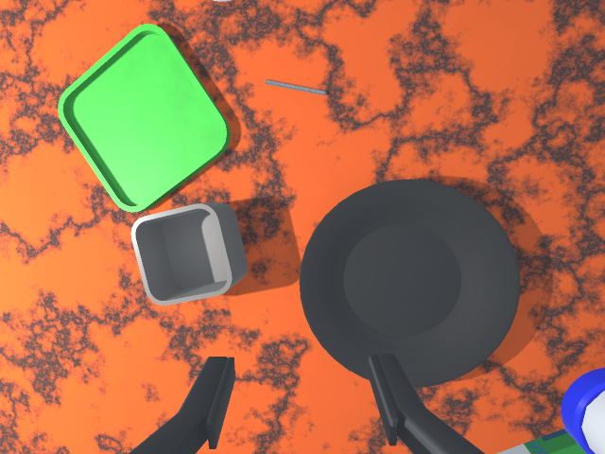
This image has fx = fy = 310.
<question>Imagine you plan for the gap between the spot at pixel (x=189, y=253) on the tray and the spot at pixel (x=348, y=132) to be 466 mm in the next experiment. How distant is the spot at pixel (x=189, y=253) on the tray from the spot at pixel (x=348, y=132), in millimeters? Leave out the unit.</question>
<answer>211</answer>
